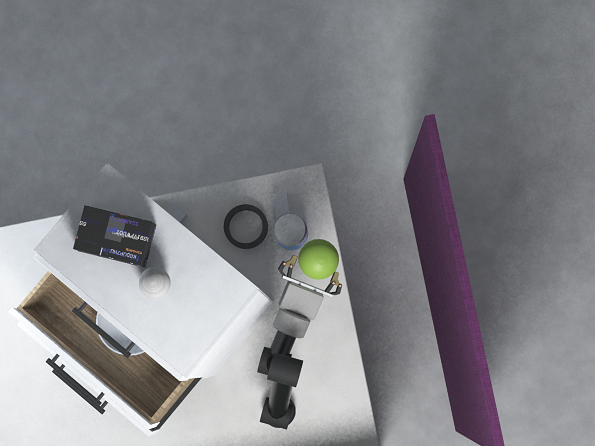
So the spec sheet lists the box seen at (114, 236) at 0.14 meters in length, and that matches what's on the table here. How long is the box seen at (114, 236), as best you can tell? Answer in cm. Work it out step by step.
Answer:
Real size ≈ 14.0 cm (as stated)
There's nothing to calculate: the length is 14.0 cm.
